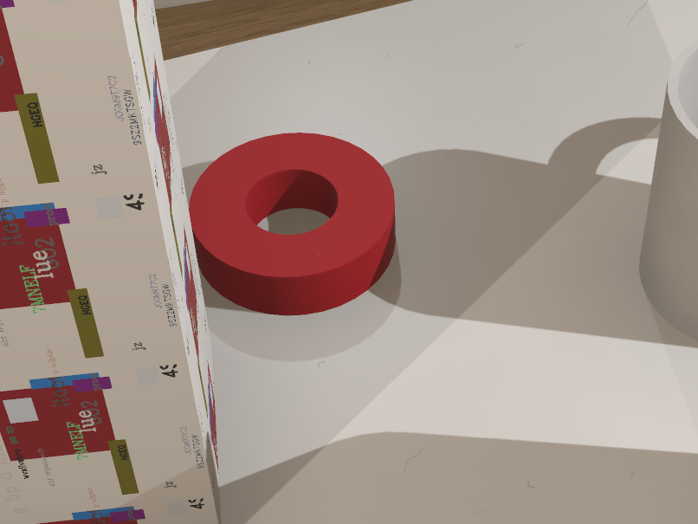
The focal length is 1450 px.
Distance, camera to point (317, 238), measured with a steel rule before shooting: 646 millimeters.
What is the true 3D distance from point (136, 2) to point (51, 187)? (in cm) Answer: 6.1 cm
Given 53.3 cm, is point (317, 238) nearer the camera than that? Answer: no
